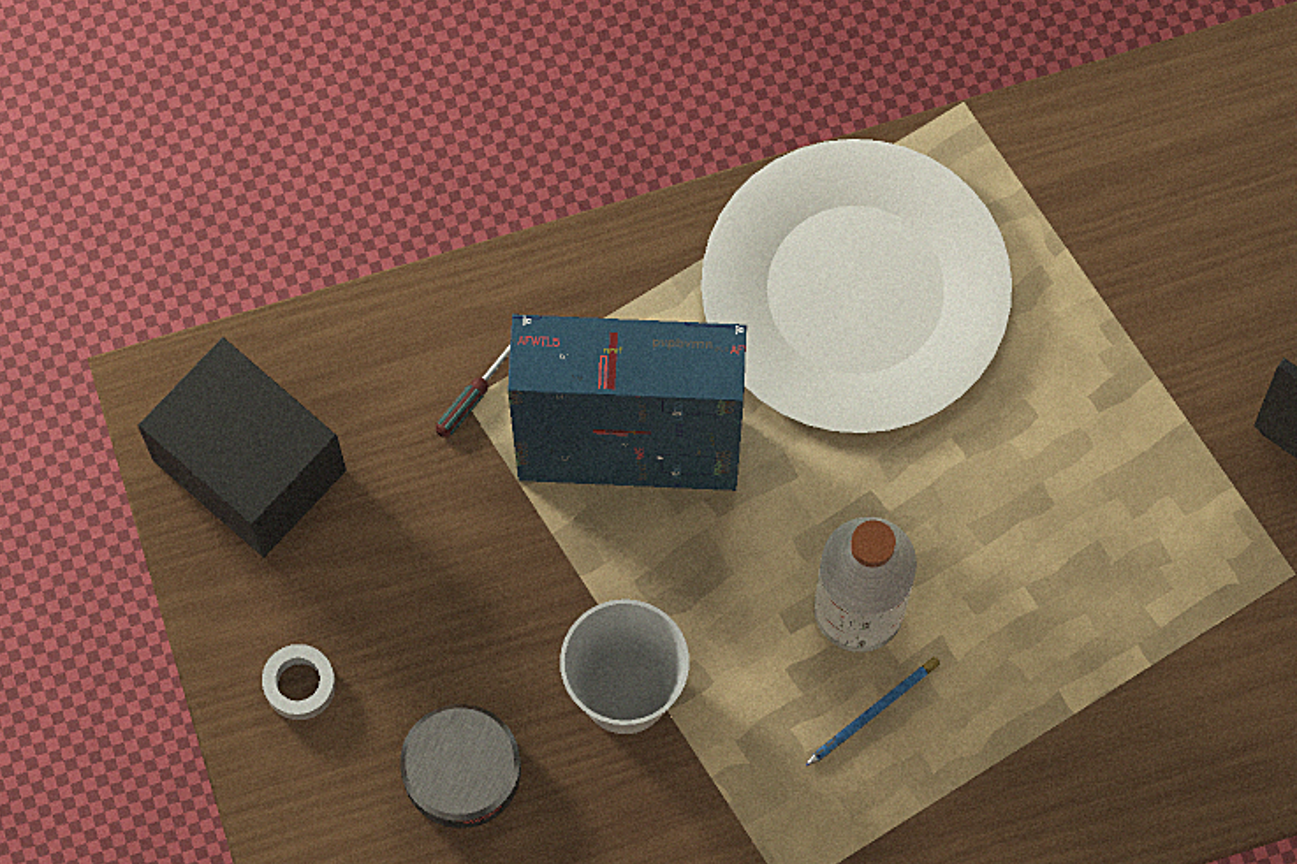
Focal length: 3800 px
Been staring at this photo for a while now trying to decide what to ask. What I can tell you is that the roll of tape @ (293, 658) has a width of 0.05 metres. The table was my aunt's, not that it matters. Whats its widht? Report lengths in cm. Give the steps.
True span ≈ 5.0 cm (as stated)
There's nothing to calculate: the width is 5.0 cm.
